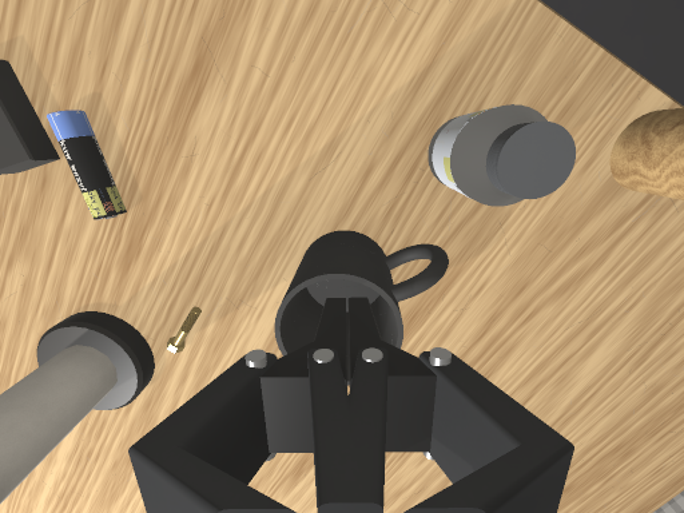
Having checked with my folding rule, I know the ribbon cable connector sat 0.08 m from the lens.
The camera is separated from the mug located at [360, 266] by 0.18 m.
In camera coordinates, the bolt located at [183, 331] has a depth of 0.27 m.
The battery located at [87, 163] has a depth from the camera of 0.219 m.
